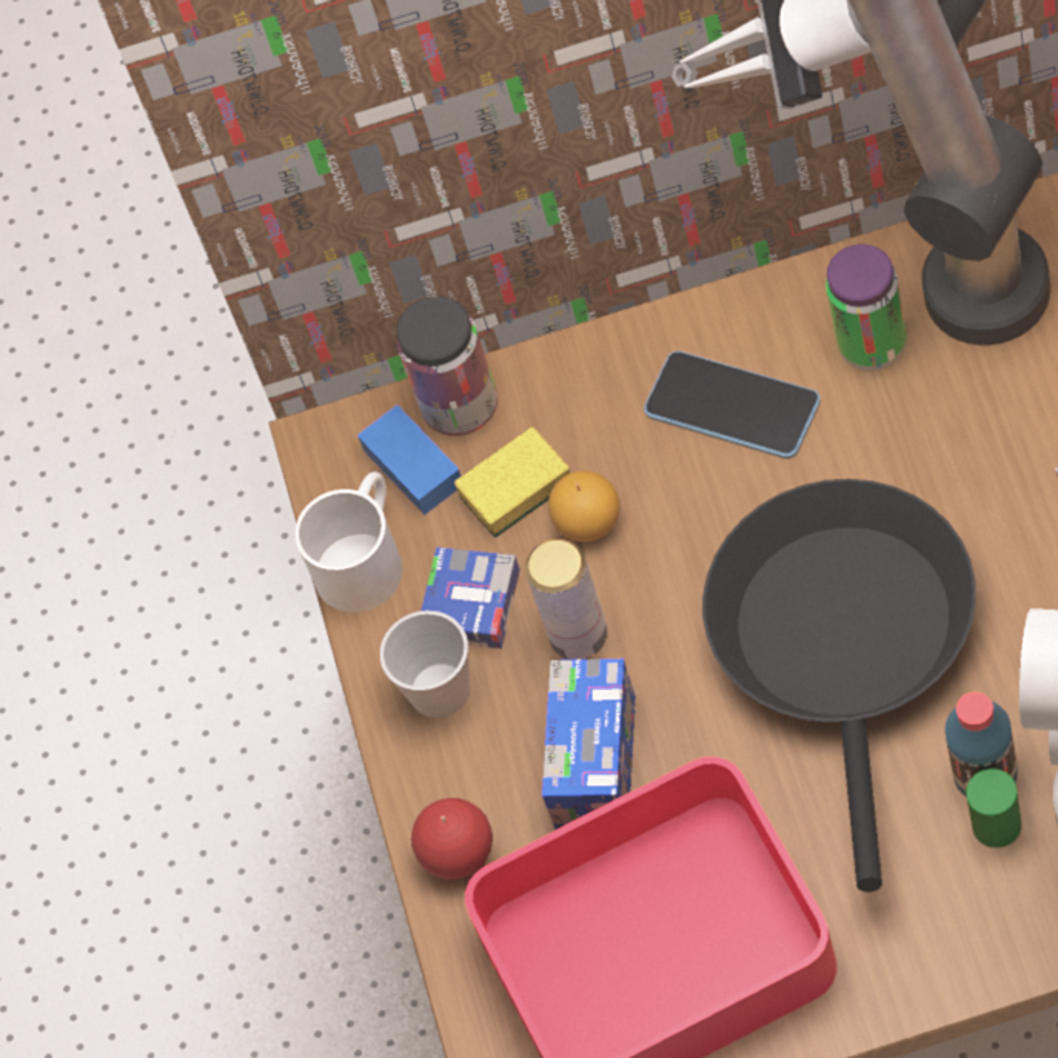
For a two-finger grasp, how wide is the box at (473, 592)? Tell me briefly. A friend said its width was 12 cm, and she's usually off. Around 8 cm, I'd say.
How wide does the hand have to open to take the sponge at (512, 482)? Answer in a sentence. That'd be about 6 cm.
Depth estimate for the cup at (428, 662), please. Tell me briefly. Maybe 380 cm.
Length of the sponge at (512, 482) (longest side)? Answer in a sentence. It's about 9 cm long.
